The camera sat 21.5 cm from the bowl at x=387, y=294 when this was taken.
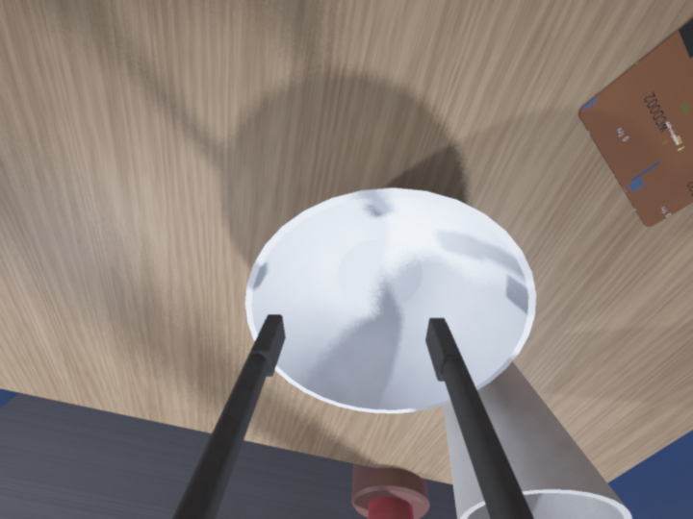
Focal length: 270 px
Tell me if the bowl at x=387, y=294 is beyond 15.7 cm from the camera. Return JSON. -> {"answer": true}
